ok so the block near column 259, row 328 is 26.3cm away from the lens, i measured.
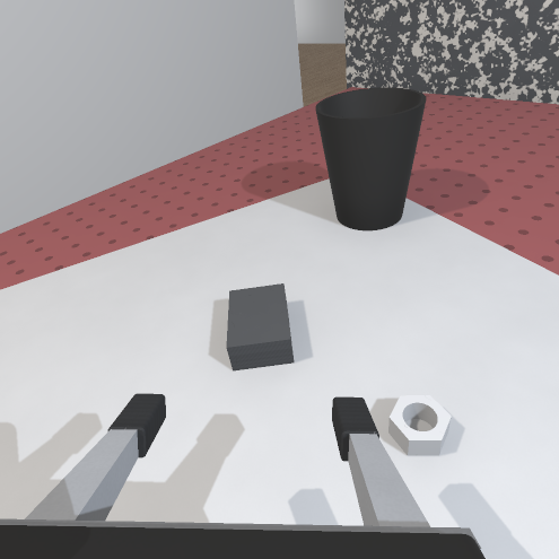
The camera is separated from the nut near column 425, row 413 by 21.8cm.
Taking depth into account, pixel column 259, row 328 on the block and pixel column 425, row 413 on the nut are 10.6cm apart.
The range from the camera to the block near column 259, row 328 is 26.3cm.
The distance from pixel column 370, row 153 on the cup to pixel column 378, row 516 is 28.4cm.
